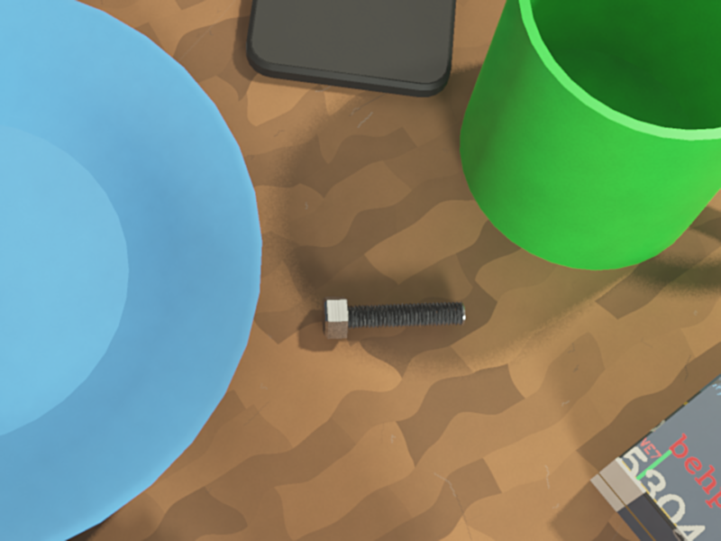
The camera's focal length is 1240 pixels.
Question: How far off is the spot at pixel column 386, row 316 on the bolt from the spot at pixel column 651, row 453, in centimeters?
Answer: Approx. 9.3cm.

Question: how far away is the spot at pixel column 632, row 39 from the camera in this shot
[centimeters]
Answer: Approx. 44.3cm.

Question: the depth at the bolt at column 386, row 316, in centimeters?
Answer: Approx. 40.1cm.

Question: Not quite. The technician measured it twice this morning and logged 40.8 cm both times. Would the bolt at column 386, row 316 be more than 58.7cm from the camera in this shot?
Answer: No.

